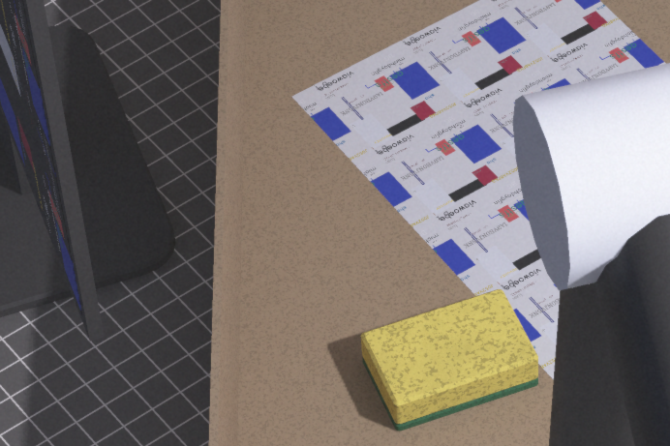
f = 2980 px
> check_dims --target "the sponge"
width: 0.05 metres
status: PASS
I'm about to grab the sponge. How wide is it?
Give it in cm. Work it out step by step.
Real size ≈ 5.0 cm (as stated)
No estimate is needed, so the answer is 5.0 cm.
